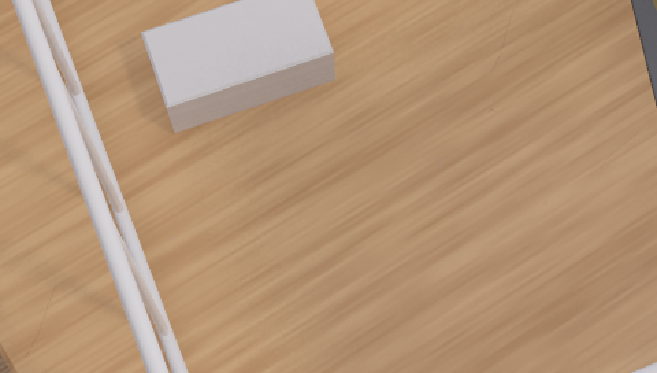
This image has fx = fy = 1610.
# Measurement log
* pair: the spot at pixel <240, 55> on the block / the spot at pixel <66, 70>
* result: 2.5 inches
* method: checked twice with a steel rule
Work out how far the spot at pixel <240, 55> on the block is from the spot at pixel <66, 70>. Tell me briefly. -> 2.5 inches, as you mentioned.
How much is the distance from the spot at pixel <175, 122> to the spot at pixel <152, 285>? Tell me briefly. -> 2.4 inches
